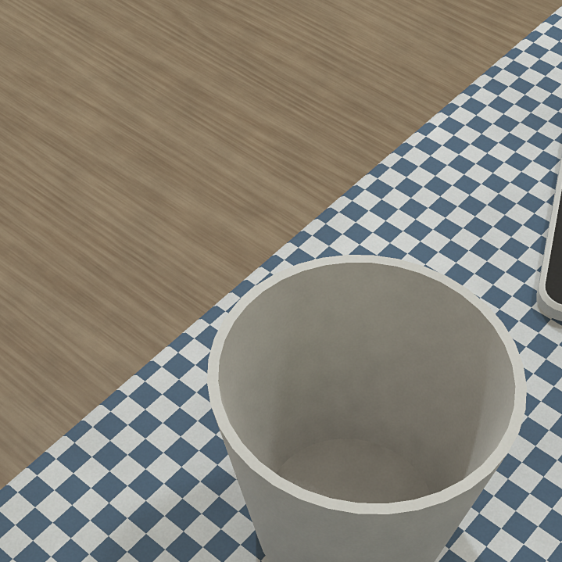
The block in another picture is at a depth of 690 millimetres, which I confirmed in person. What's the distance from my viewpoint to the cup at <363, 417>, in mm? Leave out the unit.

383

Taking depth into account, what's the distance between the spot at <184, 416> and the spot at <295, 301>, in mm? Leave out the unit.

77

